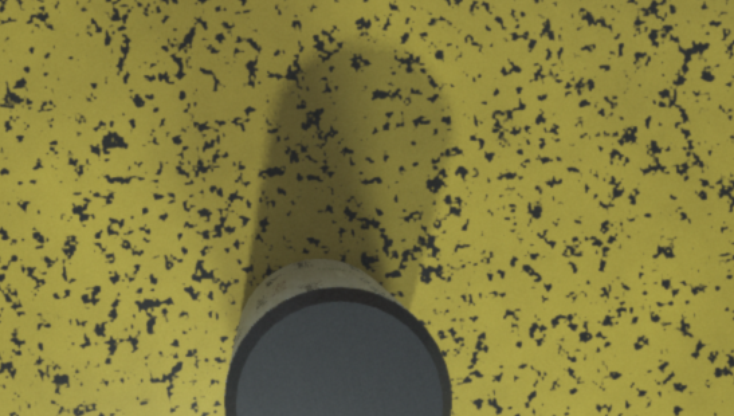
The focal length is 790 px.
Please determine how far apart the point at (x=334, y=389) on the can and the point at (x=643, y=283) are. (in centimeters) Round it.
19 centimeters
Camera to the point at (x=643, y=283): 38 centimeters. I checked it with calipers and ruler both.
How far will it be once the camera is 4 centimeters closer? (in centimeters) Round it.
34 centimeters
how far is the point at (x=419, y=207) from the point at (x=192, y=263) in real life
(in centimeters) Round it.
11 centimeters
